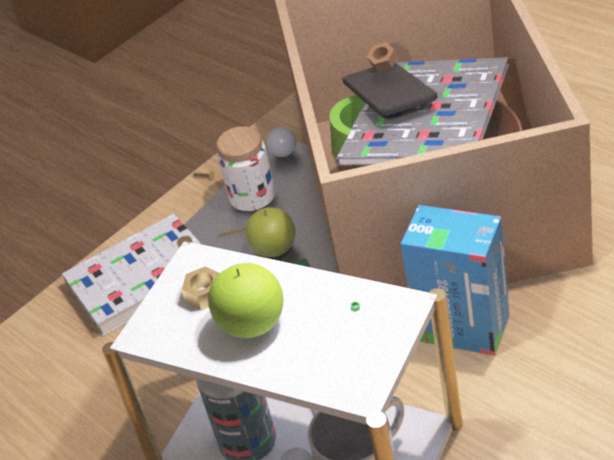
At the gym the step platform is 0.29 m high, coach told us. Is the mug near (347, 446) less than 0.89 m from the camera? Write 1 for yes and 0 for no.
0
